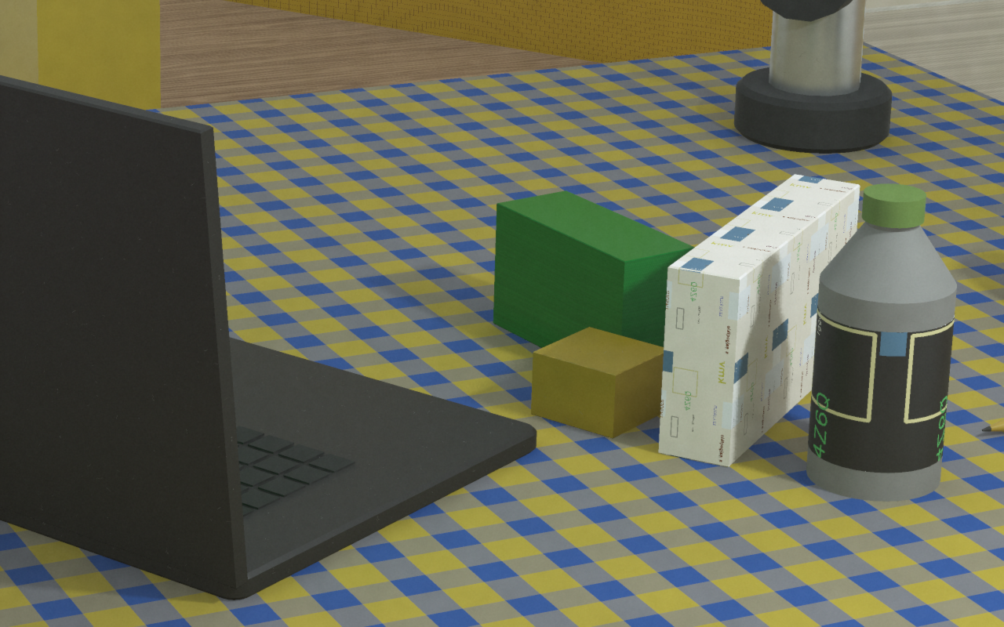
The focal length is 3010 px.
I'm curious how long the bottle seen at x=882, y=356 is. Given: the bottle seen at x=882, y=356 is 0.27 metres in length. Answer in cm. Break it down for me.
Real size = 27.0 cm (from the question)
So the length is 27.0 cm.
